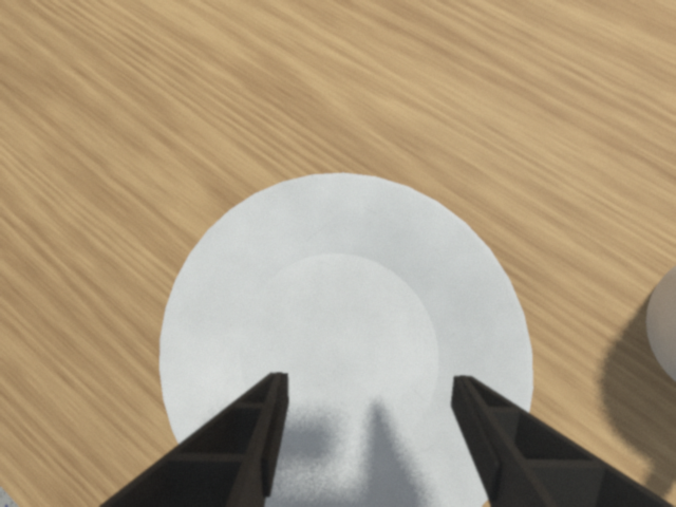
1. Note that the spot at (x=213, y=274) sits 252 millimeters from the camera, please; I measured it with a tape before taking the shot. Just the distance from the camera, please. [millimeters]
252 millimeters.
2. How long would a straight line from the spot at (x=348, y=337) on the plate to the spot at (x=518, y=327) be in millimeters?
Roughly 98 millimeters.
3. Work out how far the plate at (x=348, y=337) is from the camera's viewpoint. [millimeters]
Roughly 243 millimeters.
